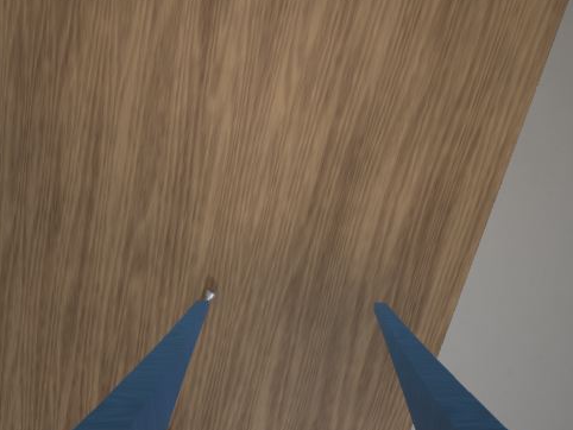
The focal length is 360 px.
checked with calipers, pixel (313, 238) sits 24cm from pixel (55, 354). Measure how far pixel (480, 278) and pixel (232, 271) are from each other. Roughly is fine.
98cm
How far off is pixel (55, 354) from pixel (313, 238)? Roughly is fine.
24cm
